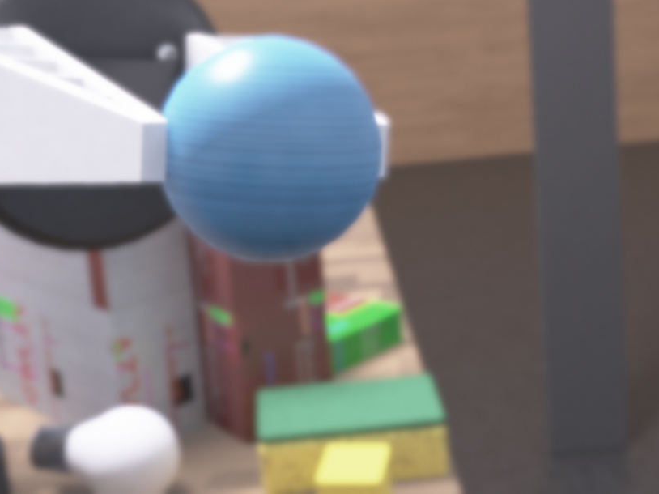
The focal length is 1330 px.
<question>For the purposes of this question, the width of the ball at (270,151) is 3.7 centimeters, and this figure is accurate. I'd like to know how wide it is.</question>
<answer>3.7 centimeters wide.</answer>
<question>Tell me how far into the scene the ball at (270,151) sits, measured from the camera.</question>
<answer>The camera is 21.9 centimeters from the ball at (270,151).</answer>
